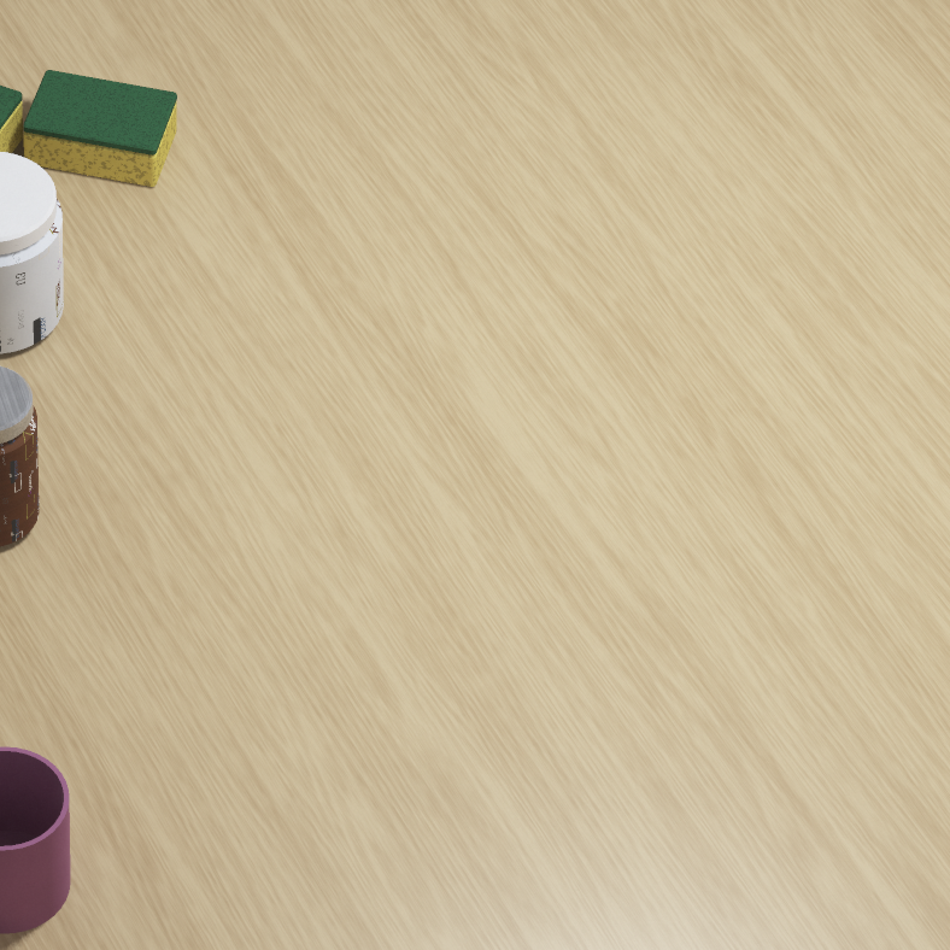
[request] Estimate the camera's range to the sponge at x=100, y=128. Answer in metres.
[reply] 2.9 metres
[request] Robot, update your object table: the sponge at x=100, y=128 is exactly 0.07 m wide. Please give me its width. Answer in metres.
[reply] 0.07 metres
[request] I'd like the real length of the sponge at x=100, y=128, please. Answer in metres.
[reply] 0.1 metres
